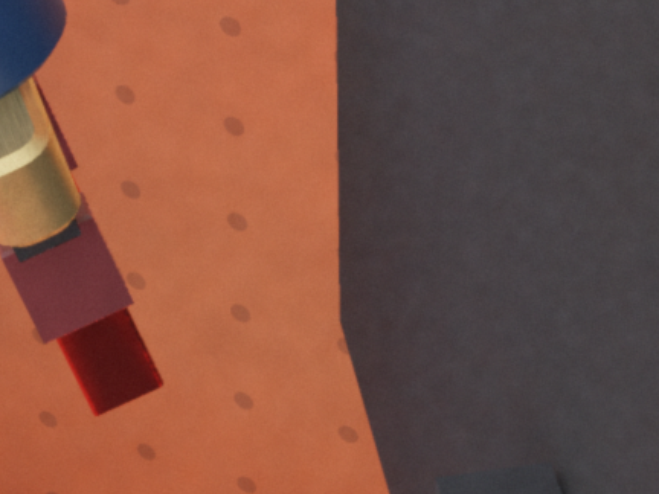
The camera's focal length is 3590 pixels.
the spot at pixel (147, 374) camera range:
101.2 cm
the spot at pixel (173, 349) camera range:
128.8 cm
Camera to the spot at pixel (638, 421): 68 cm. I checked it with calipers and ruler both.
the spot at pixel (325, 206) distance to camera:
121.1 cm
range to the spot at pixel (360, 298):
102.8 cm
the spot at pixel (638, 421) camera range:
68 cm
